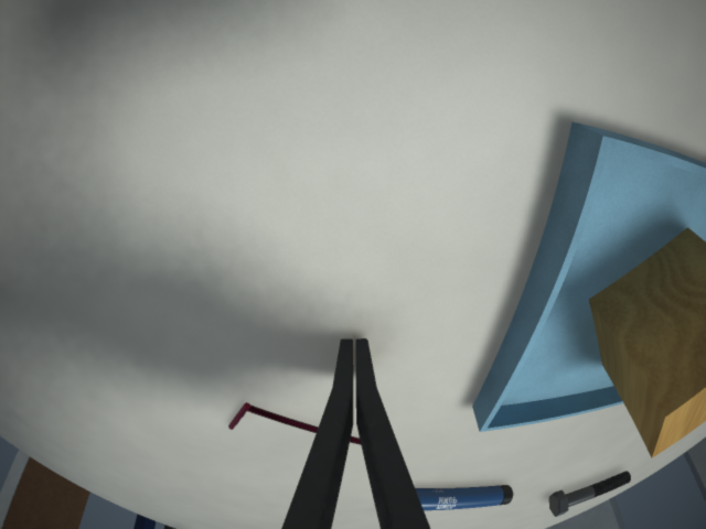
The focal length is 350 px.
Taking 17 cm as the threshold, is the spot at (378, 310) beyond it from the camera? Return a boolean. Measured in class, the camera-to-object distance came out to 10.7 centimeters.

false

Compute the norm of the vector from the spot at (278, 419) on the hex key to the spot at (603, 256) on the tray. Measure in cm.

14.1

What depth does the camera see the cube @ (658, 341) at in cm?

7.6

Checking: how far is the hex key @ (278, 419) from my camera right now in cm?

13.9

